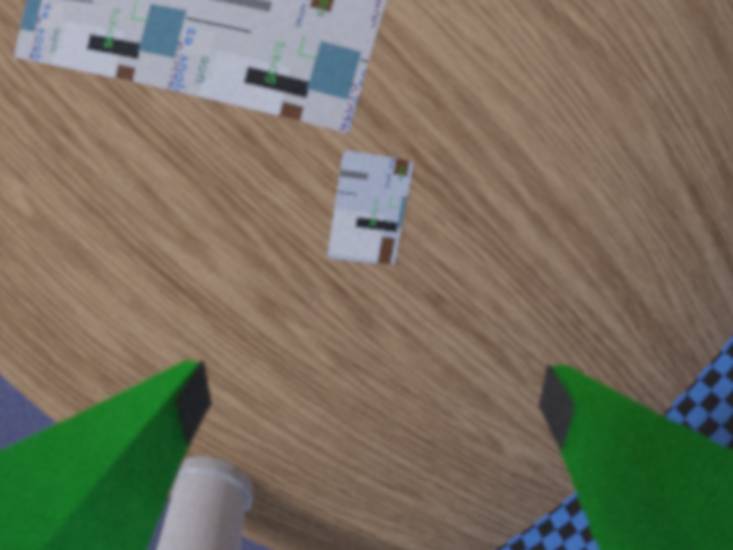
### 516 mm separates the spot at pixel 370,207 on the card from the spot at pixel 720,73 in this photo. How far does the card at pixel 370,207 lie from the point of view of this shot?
472 mm.

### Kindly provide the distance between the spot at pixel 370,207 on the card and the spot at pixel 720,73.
516 mm.

